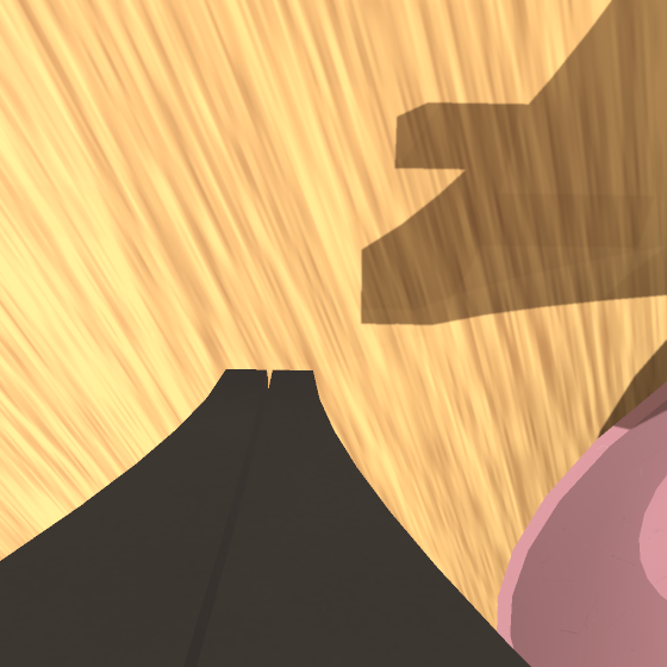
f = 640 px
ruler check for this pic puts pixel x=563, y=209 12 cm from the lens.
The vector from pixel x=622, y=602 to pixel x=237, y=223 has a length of 15 cm.
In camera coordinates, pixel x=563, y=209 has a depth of 12 cm.
